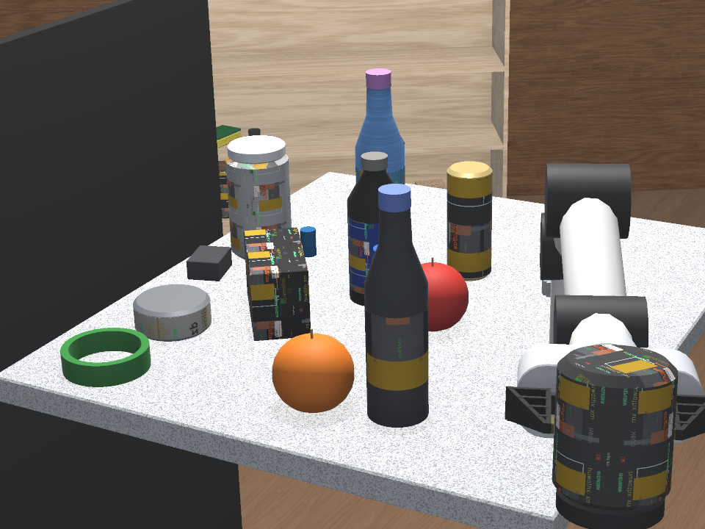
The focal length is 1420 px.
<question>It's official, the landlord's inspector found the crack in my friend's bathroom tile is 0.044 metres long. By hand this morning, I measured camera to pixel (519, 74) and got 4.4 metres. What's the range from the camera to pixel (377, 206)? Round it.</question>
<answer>about 1.6 metres</answer>
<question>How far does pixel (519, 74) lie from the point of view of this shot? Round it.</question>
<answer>4.4 metres</answer>
